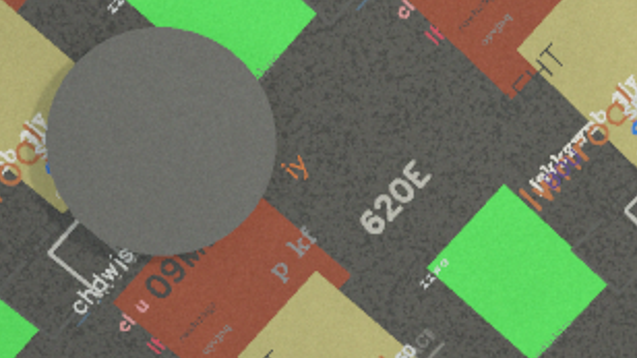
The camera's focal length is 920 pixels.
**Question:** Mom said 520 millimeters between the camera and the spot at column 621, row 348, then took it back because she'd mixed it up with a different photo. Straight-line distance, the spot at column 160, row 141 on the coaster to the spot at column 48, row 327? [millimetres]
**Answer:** around 88 millimeters

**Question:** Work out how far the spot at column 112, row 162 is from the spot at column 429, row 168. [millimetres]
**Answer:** around 125 millimeters

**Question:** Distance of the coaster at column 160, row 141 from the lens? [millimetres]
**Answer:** around 349 millimeters

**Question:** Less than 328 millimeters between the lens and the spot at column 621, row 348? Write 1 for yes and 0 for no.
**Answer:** 0

